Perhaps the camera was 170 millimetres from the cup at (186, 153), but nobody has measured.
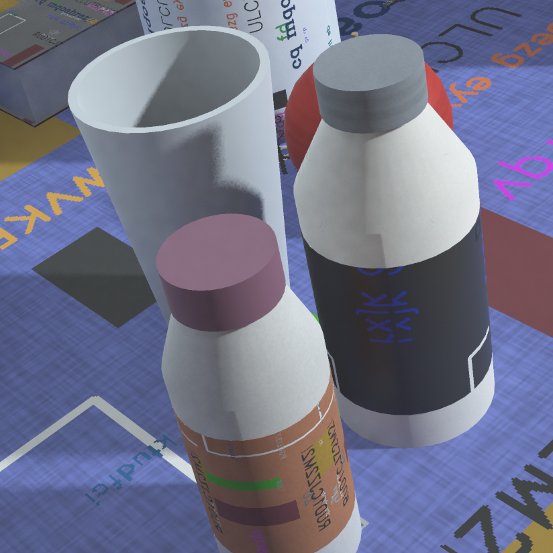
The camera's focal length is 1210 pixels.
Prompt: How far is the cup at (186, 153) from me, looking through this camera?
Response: 365 millimetres

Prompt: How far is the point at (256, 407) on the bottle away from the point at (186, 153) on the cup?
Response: 99 millimetres

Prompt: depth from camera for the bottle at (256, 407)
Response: 299 millimetres

